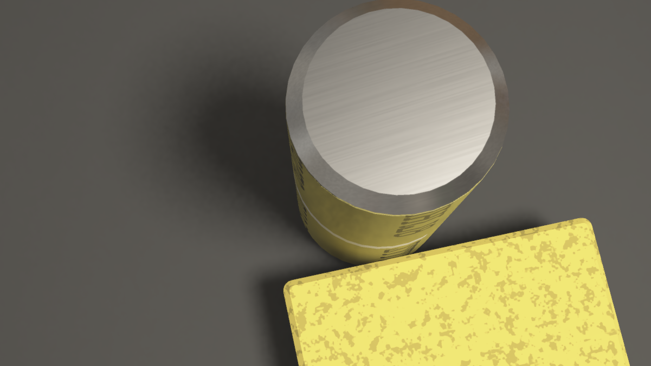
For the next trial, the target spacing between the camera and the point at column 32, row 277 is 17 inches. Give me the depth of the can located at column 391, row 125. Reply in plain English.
The z-distance from the camera to the can located at column 391, row 125 is 8.6 inches.

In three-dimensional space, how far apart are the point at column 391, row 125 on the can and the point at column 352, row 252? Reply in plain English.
The straight-line distance between the point at column 391, row 125 on the can and the point at column 352, row 252 is 3.8 inches.

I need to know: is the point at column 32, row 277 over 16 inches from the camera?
Nope.

